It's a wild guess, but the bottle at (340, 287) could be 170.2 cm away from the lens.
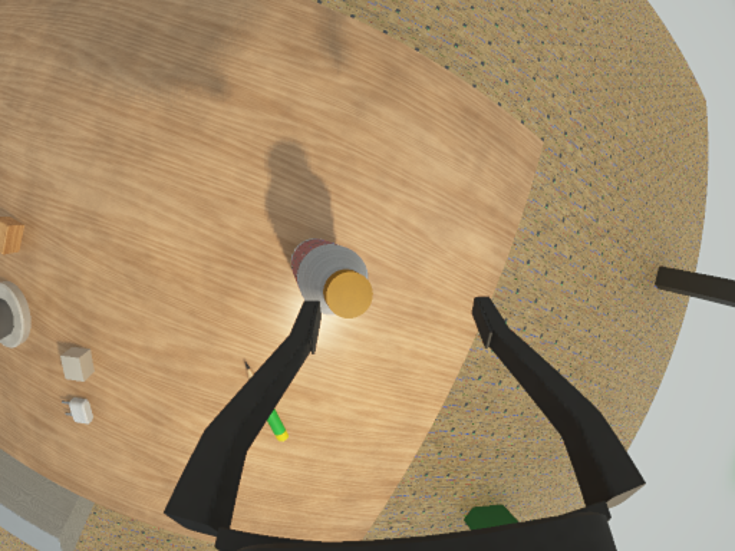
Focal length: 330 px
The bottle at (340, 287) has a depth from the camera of 20.1 cm.
